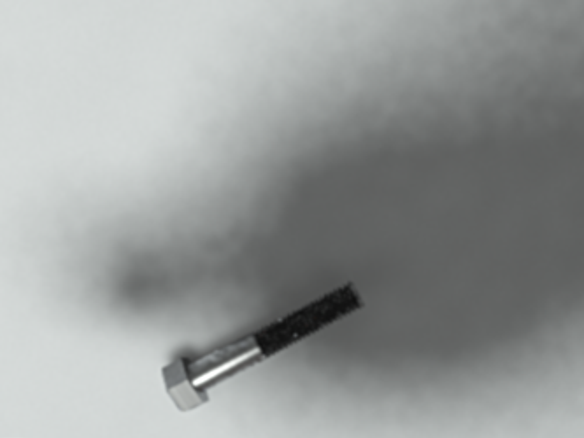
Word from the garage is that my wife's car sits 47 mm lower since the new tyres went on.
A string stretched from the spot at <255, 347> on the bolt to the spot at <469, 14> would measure 69 mm.
